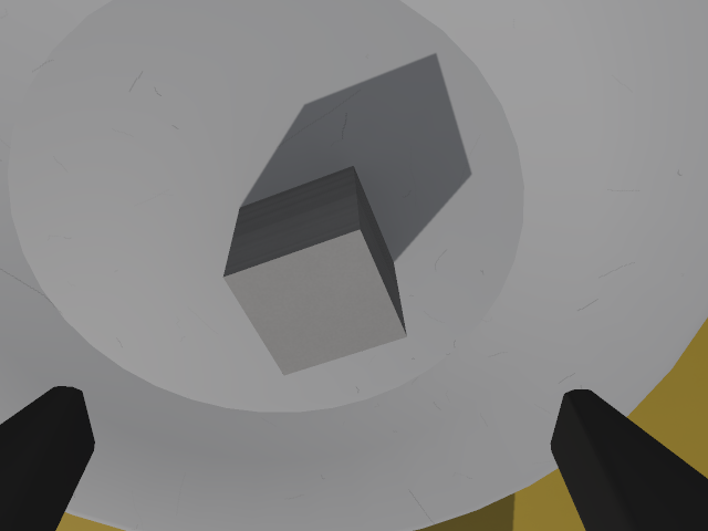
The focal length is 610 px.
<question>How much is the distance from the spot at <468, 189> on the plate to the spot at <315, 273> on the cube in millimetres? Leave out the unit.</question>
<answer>57</answer>
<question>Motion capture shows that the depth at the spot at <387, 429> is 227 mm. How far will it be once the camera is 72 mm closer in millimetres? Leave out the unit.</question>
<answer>155</answer>
